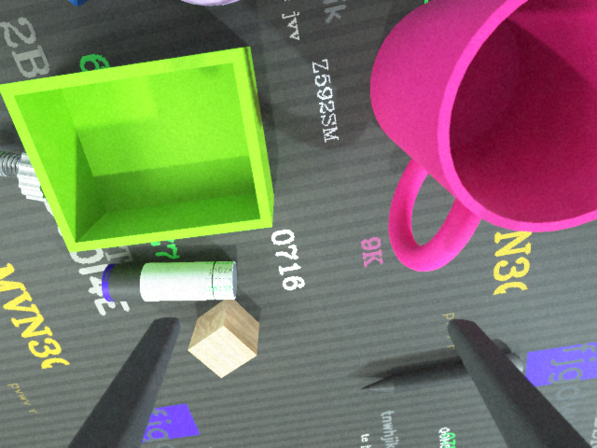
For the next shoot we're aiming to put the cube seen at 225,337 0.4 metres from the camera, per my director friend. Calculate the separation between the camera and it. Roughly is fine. About 0.21 metres.
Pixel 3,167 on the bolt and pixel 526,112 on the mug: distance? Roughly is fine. About 0.24 metres.
